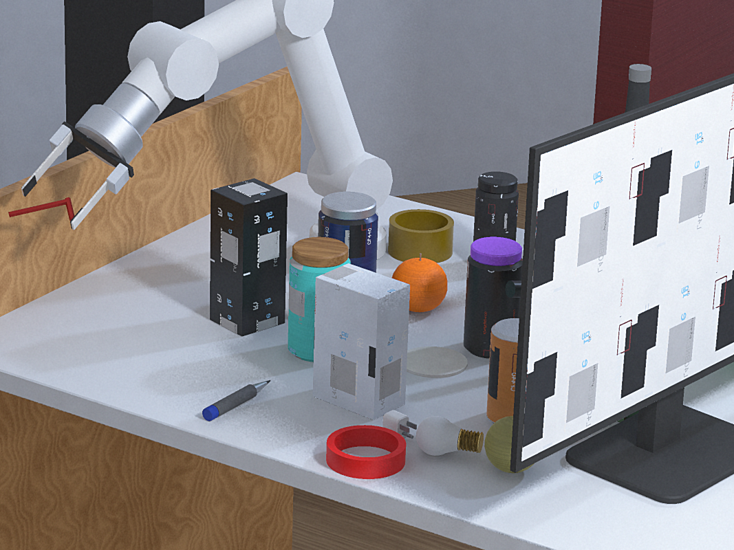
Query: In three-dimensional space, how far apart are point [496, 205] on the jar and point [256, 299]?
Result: 0.4 m
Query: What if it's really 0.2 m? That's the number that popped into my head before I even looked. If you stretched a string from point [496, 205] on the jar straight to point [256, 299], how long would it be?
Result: 0.4 m
